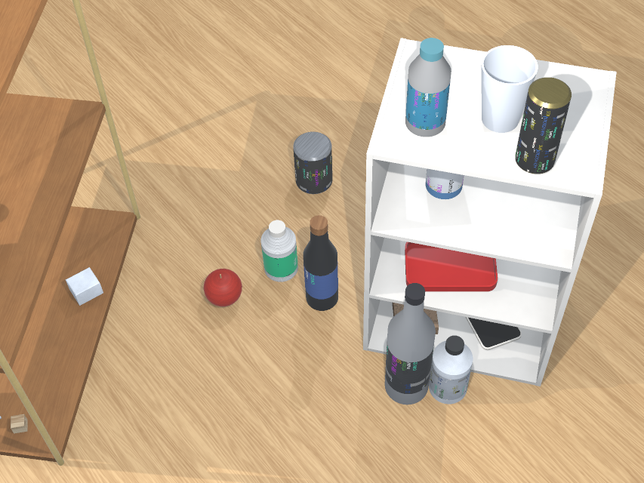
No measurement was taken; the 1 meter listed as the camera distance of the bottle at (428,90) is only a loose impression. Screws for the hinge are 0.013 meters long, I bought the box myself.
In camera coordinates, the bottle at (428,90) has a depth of 1.32 meters.
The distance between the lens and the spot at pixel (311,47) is 2.26 meters.
